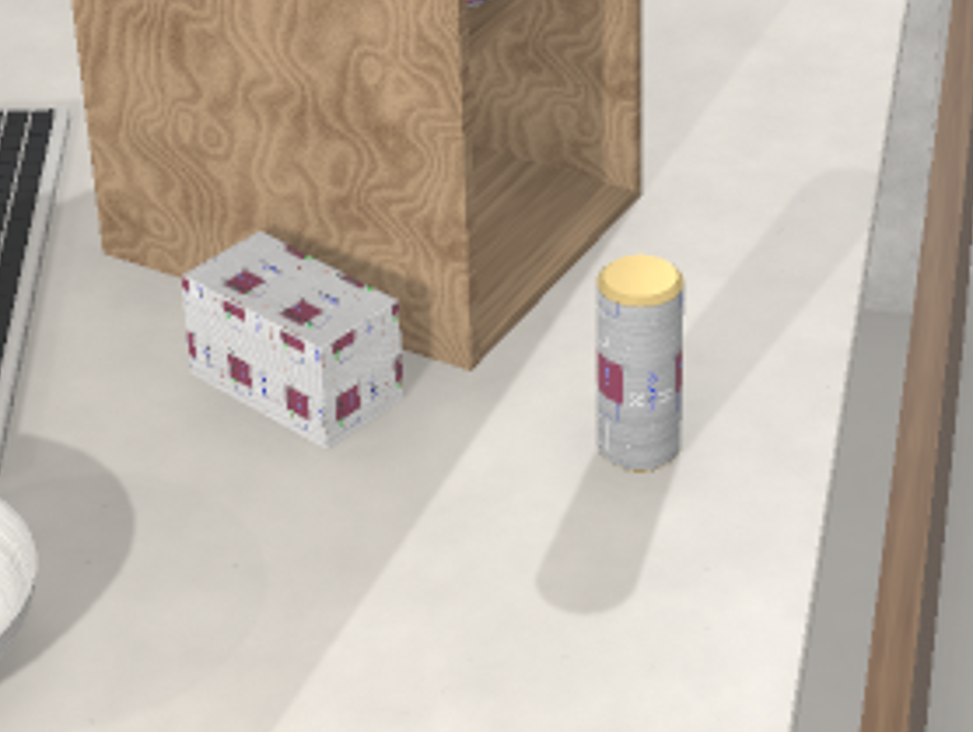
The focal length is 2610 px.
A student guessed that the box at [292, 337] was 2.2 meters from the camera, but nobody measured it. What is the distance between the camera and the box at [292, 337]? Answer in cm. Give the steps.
Real size ≈ 15.6 cm
Opposite edges: (182, 284), (401, 394)
Size in pixels = √((401 − 182)² + (394 − 284)²) = 245 px
Distance from the camera = focal length × real size ÷ size in pixels = 2610 × 15.6 ÷ 245 = 166.2 cm
